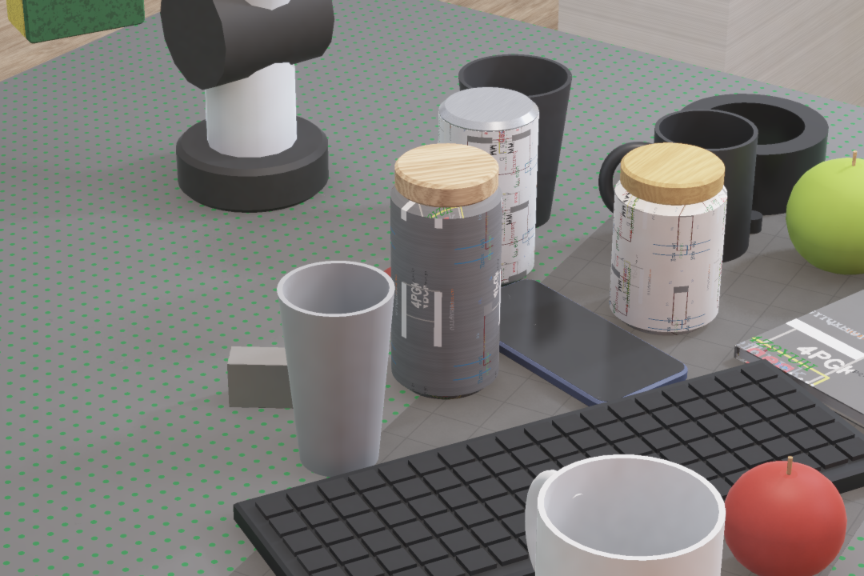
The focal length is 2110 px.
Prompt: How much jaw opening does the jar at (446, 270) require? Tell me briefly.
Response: 6.6 cm or so.

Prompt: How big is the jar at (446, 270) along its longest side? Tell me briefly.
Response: That's around 15.6 cm.

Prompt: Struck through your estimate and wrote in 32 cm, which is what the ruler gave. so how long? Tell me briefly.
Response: According to the information above, 32 cm.

